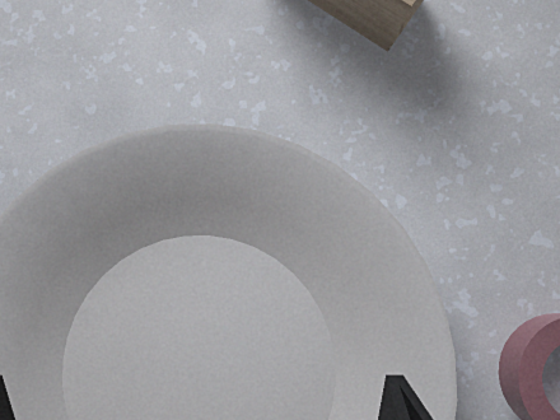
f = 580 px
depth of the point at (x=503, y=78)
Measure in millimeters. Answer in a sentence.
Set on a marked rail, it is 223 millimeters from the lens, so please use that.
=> No need to estimate: it's 223 millimeters.
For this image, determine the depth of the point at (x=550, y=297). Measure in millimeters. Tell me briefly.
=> 212 millimeters from the camera.
